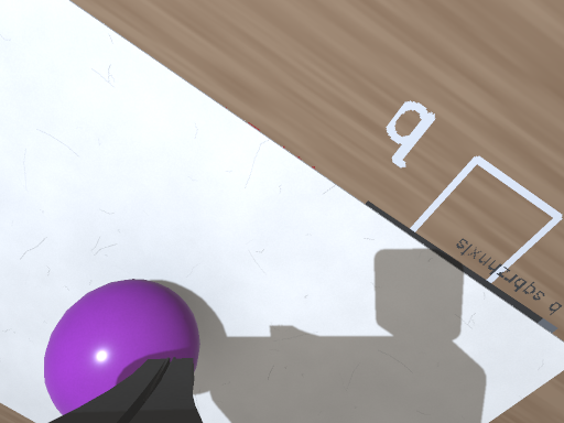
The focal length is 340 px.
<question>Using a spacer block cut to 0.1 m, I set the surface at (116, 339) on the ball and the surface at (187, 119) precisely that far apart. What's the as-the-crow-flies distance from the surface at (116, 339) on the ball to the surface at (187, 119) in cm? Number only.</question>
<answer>10</answer>
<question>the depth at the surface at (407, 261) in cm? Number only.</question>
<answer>16.9</answer>
